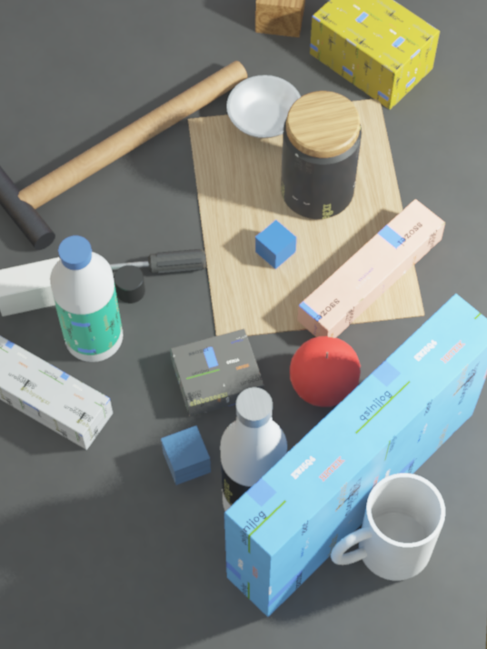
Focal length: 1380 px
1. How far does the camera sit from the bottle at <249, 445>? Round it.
Roughly 120 cm
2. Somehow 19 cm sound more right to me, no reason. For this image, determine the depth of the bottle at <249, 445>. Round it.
Roughly 120 cm
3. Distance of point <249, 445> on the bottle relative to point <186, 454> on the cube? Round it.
Roughly 16 cm
